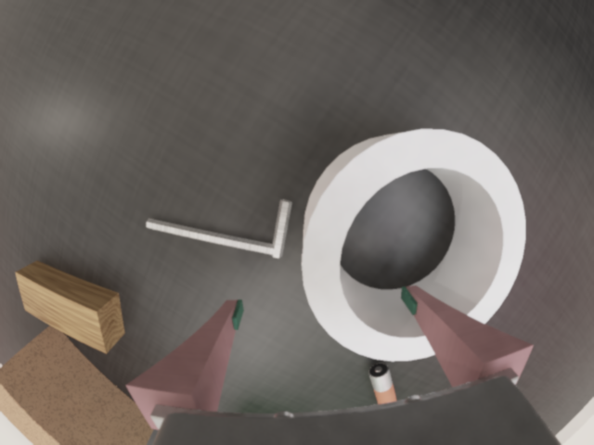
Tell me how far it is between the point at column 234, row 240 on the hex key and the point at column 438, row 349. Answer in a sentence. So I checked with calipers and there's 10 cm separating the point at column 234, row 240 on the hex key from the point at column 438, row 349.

I get 10 cm.

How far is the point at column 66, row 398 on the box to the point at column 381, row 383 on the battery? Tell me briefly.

Straight line: 22.8 cm.

